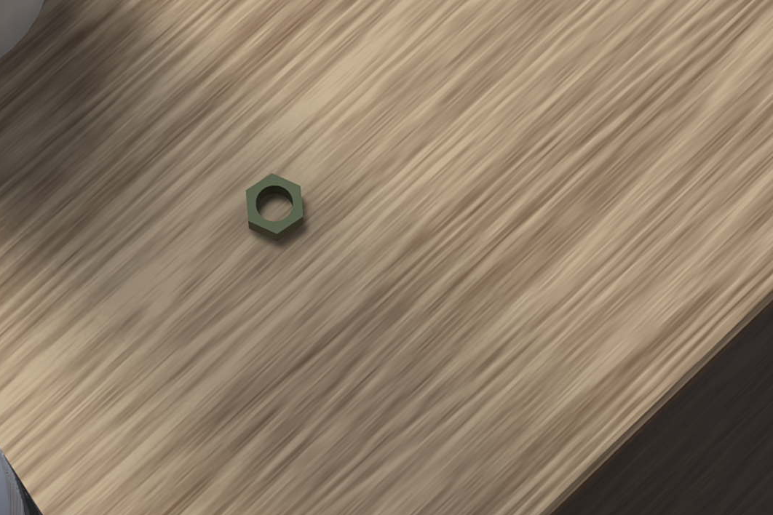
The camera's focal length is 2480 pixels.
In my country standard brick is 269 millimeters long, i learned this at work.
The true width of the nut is 16 millimeters.
